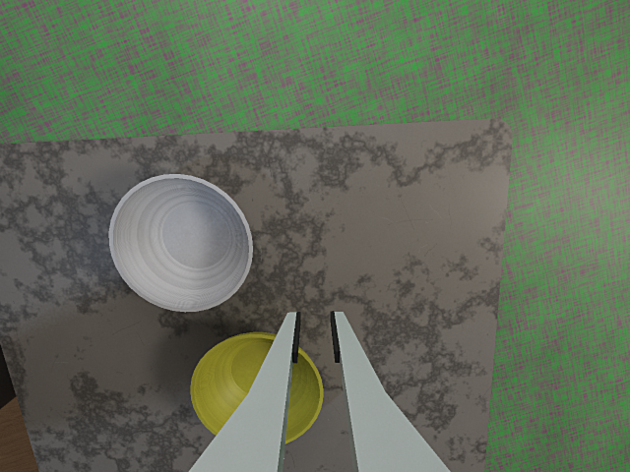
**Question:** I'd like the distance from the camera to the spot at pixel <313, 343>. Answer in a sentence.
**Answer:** The spot at pixel <313, 343> sits 30.8 cm from the camera.

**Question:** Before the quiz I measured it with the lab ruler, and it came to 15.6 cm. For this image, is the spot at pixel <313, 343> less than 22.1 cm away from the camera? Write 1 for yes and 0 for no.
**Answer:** 1

